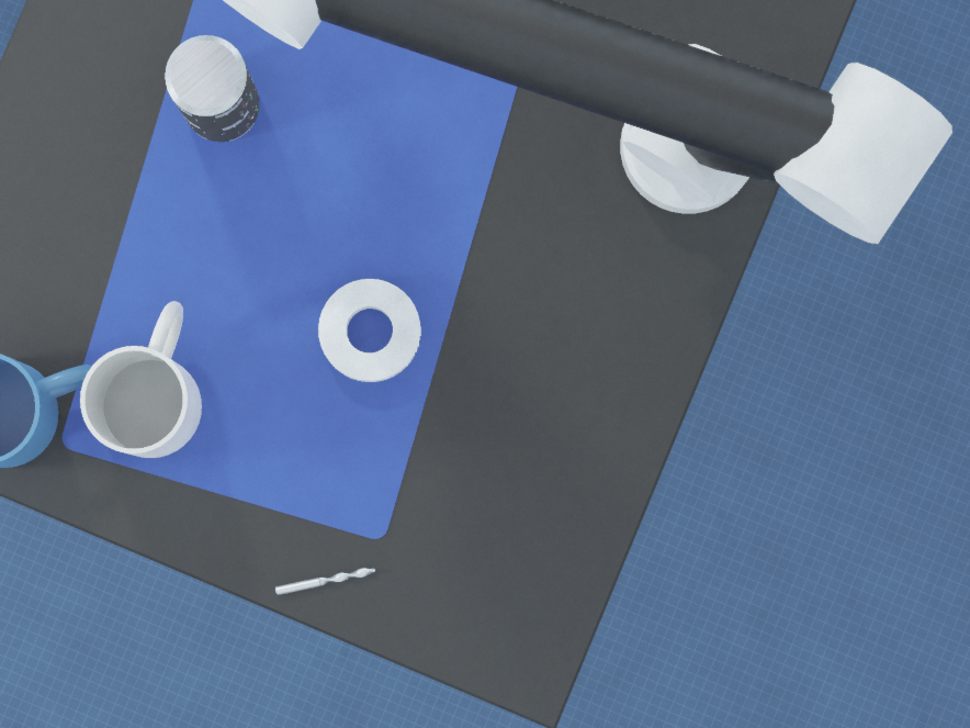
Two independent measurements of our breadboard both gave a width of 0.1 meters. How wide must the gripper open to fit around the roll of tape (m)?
0.07 meters.
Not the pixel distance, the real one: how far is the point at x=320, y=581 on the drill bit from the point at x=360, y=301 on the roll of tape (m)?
0.19 meters.
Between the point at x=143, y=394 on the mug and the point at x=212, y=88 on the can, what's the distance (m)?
0.24 meters.
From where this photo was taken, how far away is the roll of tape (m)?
2.02 meters.
